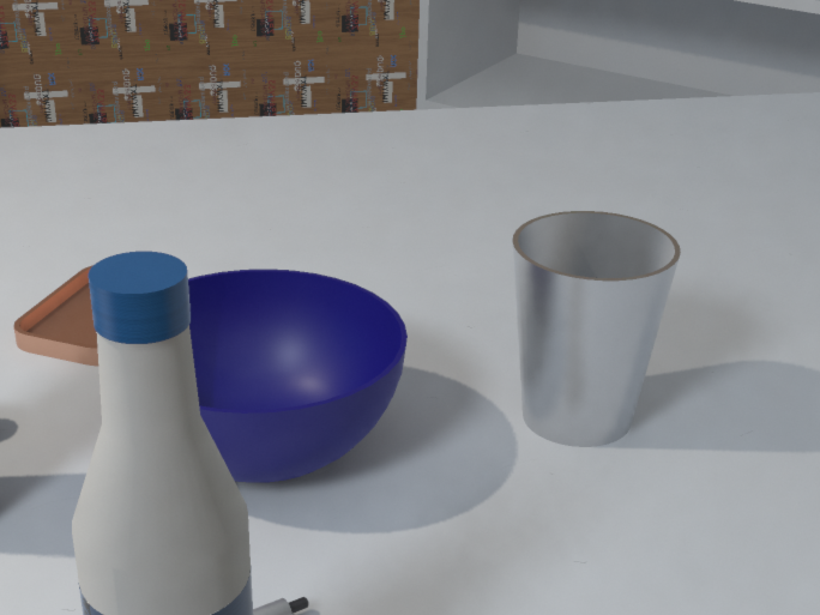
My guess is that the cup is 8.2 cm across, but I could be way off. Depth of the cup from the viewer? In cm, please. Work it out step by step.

Actual span ≈ 7.6 cm
Edges: (516, 307), (652, 346)
Span in the image = √((652 − 516)² + (346 − 307)²) = 141 px
Focal length ≈ 1330 px
Depth = focal length × actual span / span in the image = 1330 × 7.6 / 141 = 71.7 cm
